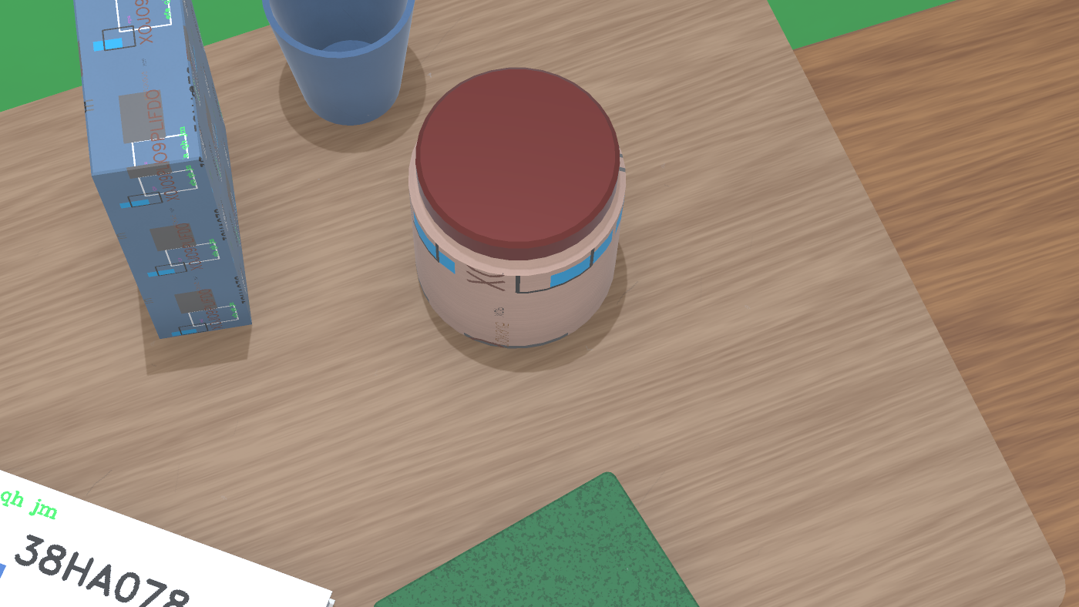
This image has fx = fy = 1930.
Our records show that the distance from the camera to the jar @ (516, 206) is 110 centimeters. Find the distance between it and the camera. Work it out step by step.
Distance from the camera ≈ 110.0 cm (from the question)
There's nothing to calculate: the depth is 110.0 cm.
